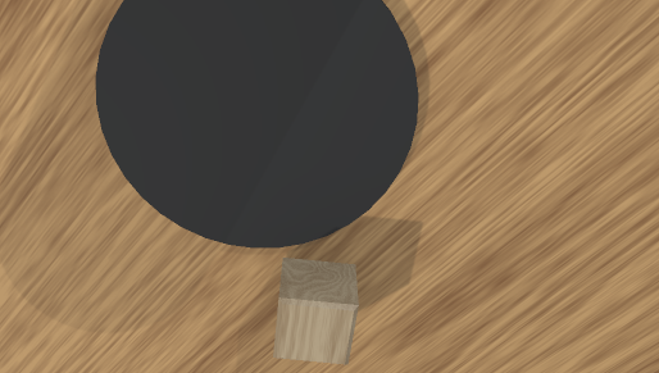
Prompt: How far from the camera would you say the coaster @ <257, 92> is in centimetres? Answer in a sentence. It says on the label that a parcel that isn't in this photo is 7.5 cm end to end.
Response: It's 18.6 cm away.

